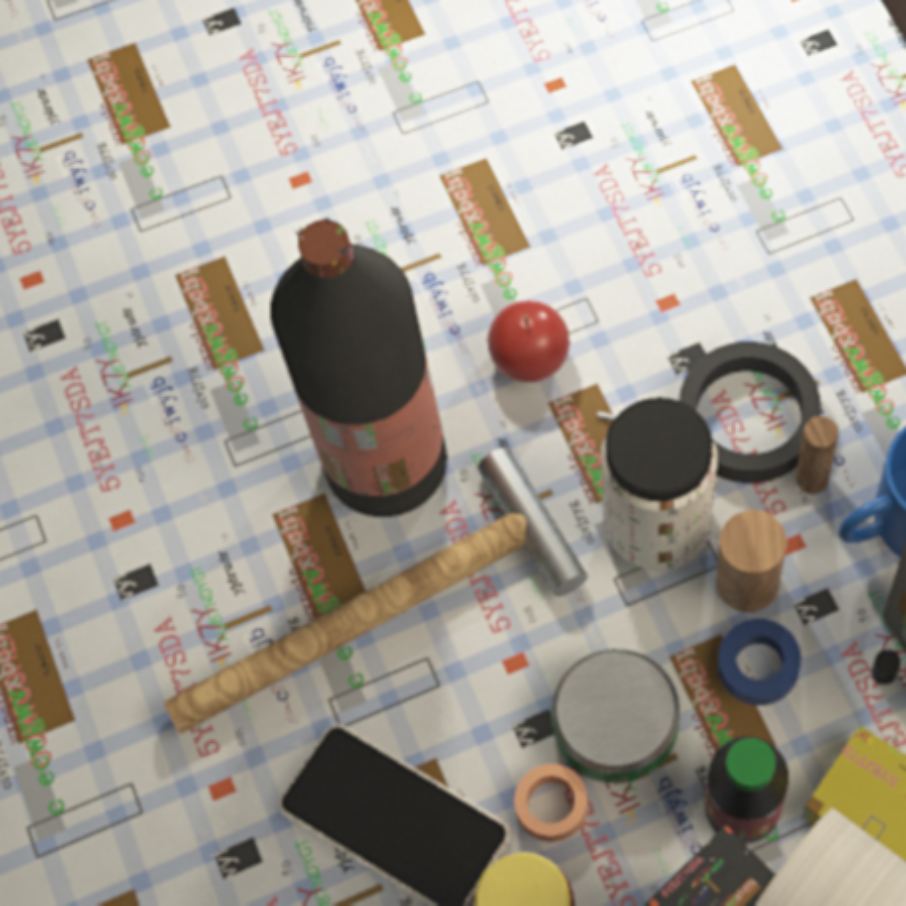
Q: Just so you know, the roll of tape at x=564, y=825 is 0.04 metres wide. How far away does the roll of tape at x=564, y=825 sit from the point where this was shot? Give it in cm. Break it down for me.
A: Real size: about 4.0 cm, as given
Opposite edges: (516, 802), (585, 802)
Size in the image = 585 - 516 = 69 px
Focal length: about 2030 px
Distance = focal length * real size / size in the image = 2030 * 4.0 / 69 = 117.7 cm
